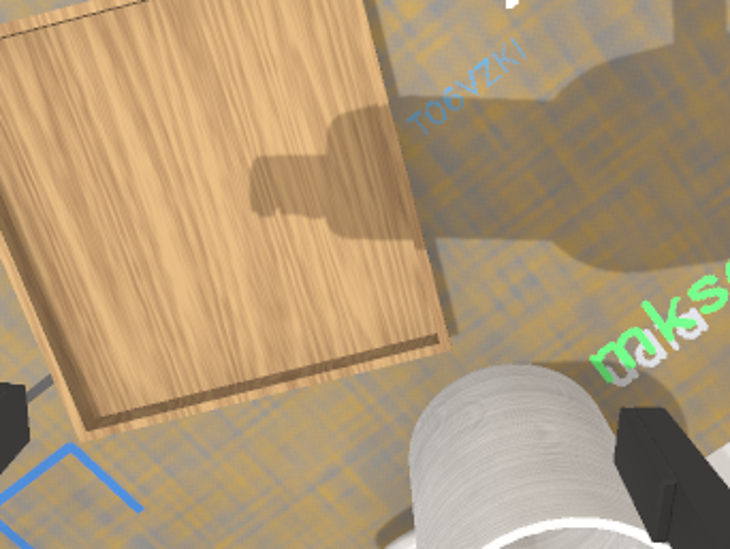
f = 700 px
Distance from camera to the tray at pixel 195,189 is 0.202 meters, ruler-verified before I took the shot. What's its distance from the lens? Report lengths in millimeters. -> 202mm
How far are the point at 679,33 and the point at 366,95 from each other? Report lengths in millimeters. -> 90mm
